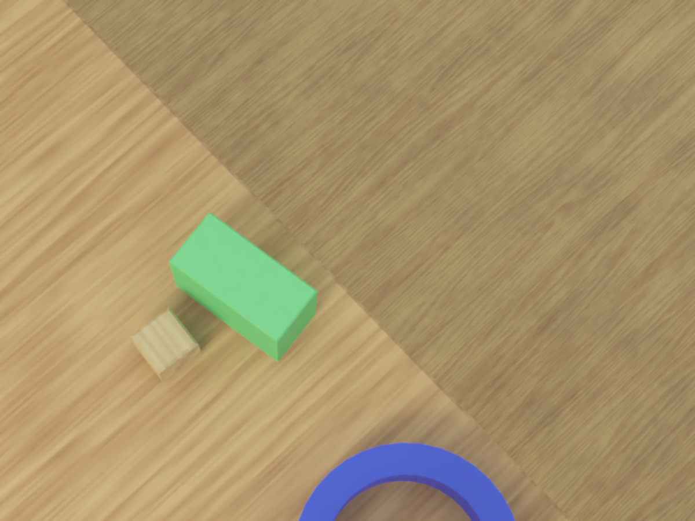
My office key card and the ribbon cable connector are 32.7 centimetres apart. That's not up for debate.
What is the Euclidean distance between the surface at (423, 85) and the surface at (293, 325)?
79.6 centimetres

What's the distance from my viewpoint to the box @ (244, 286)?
63.4 centimetres

